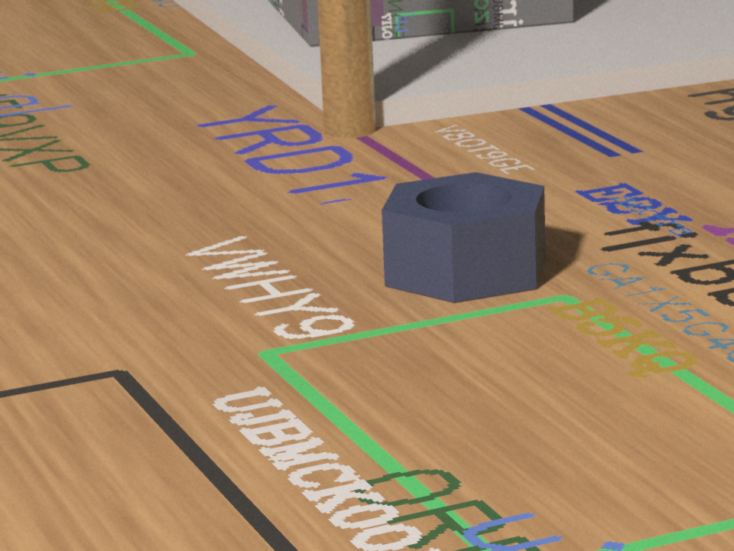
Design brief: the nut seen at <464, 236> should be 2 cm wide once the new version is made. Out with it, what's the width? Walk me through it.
Depth: about 52.3 cm
Edge pixels: (383, 240), (544, 234)
Size in the image = sqrt((544 - 383)^2 + (240 - 234)^2) = 161 px
Focal length: about 2510 px
Physical size = depth * size in the image / focal length = 52.3 * 161 / 2510 = 3.4 cm
